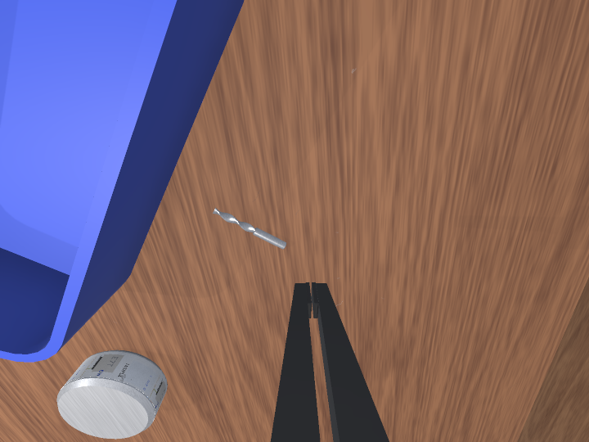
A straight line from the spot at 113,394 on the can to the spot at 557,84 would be 40.5 cm long.
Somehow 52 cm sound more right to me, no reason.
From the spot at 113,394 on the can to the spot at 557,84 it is 40.5 cm.
